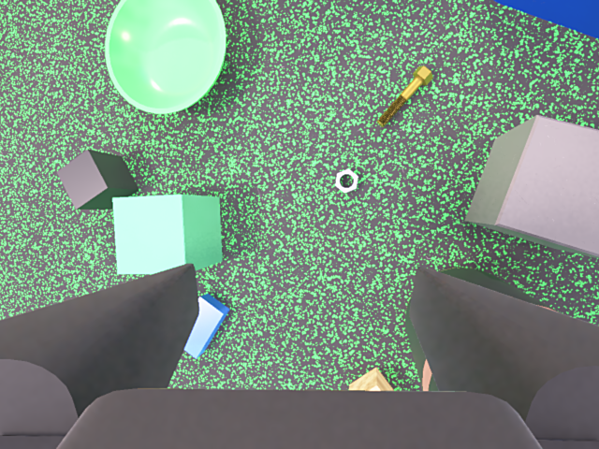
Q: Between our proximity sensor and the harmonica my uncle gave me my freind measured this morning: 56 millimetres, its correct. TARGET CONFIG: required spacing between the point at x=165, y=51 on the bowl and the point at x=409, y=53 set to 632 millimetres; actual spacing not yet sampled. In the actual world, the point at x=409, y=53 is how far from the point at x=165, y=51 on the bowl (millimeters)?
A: 162
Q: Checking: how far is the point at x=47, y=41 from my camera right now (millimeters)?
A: 248
